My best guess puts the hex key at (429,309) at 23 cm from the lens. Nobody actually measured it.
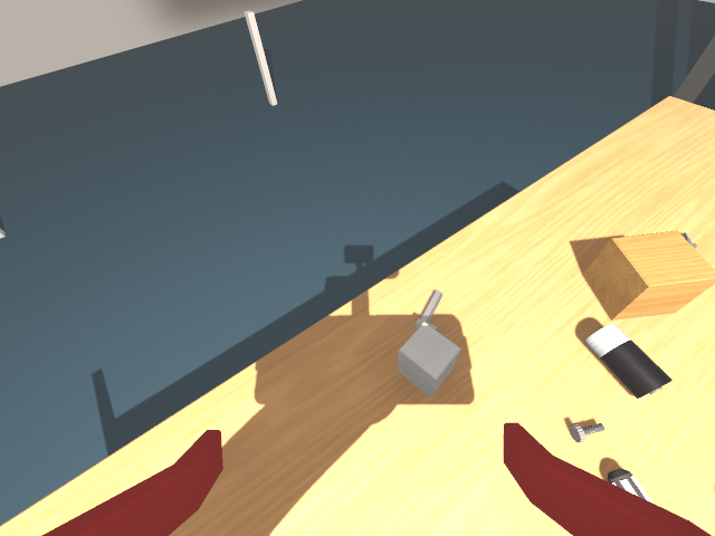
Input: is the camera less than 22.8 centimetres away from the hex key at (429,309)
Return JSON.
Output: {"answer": false}
